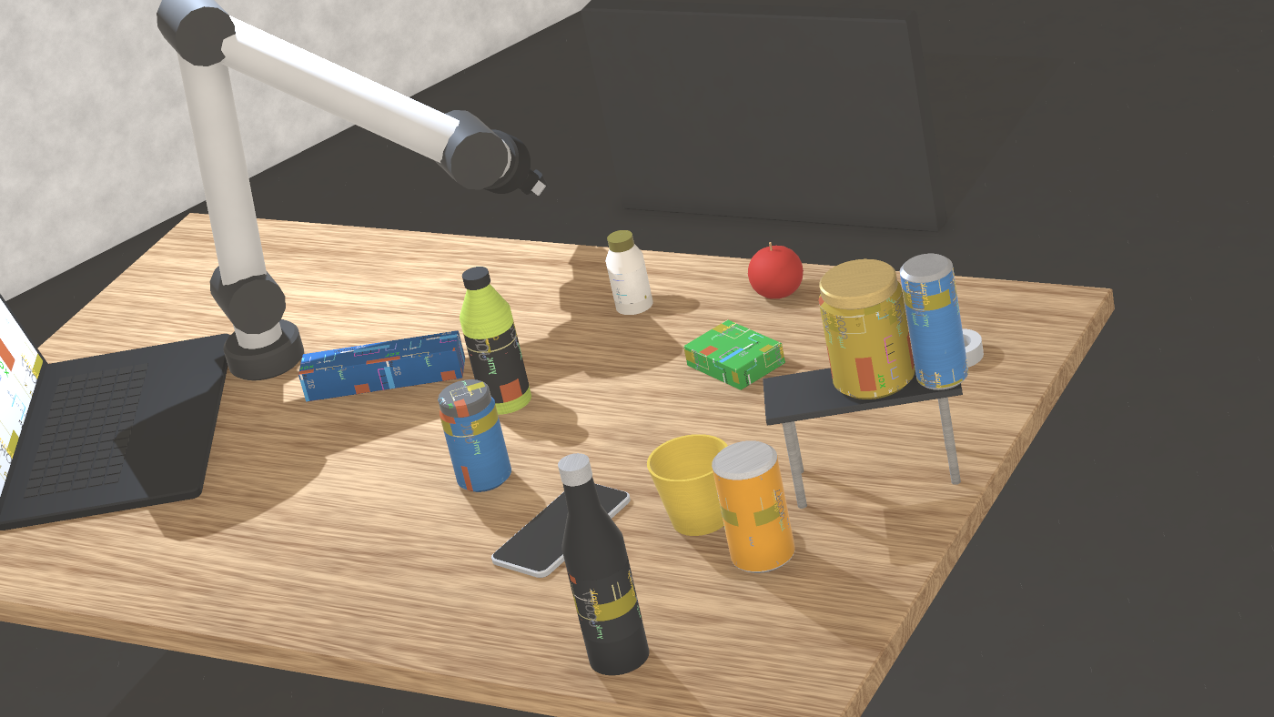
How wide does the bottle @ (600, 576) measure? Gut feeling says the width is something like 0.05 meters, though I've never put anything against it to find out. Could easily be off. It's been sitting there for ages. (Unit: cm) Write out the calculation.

Depth ≈ 273.9 cm
Edges: (567, 571), (627, 557)
Apparent size = √((627 − 567)² + (571 − 557)²) = 62 px
Focal length ≈ 2870 px
True size = depth × apparent size / focal length = 273.9 × 62 / 2870 = 5.9 cm
